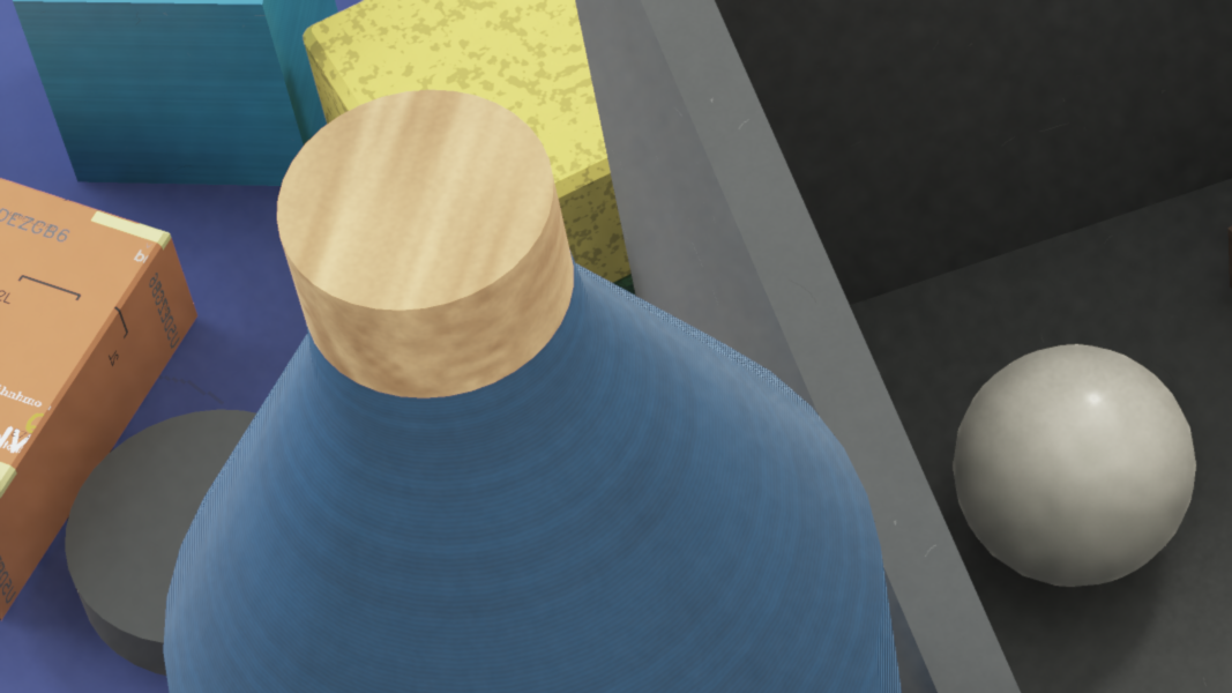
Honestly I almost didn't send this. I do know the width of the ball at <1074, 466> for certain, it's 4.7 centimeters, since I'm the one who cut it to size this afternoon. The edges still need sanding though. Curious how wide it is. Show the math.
Physical span = 4.7 cm (from the question)
No estimate is needed, so the answer is 4.7 cm.
